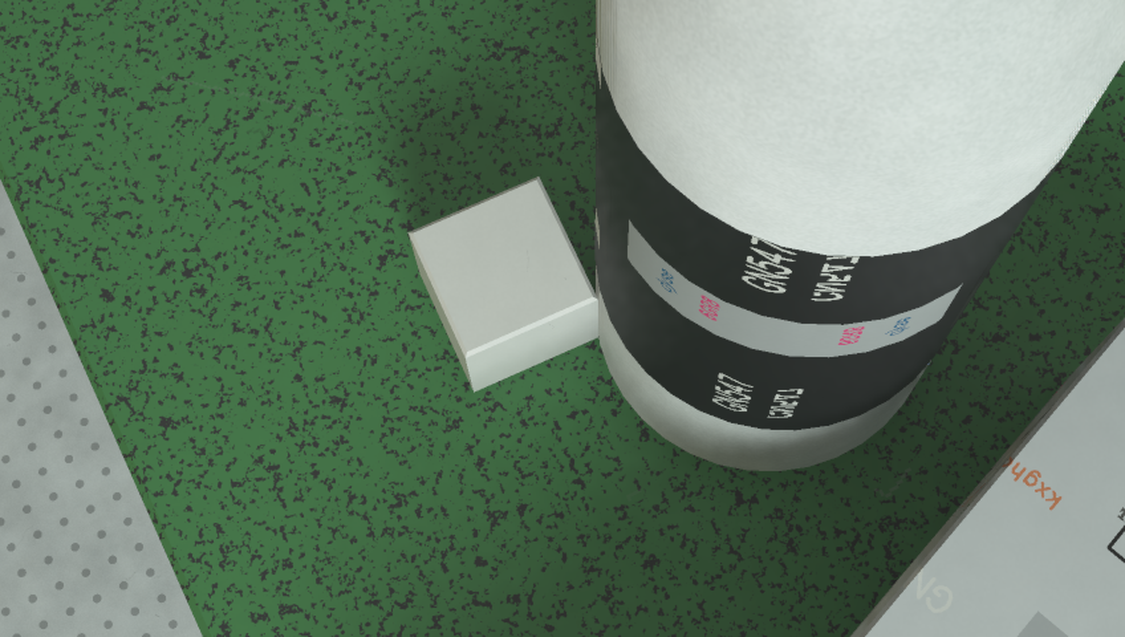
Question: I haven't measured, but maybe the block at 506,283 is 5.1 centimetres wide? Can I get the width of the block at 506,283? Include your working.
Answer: Depth ≈ 40.1 cm
Opposite edges: (439, 313), (574, 253)
Size in pixels = sqrt((574 - 439)^2 + (313 - 253)^2) = 148 px
Focal length ≈ 1900 px
True size = depth * size in pixels / focal length = 40.1 * 148 / 1900 = 3.1 cm
